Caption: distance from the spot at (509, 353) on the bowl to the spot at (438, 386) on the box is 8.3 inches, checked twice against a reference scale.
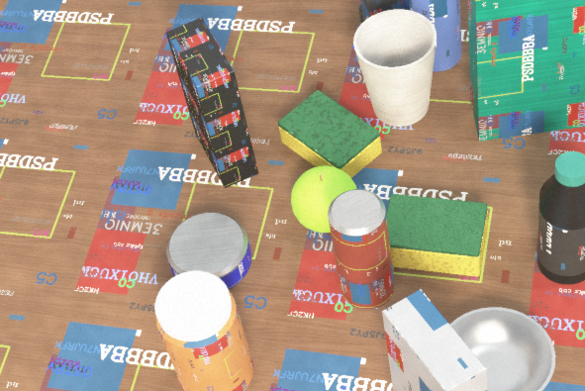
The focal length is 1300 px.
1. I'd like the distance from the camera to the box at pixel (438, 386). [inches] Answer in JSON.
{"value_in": 40.9}
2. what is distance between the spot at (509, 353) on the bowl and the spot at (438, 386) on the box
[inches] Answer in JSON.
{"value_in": 8.3}
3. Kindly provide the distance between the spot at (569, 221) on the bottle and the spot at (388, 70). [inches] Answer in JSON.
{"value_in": 10}
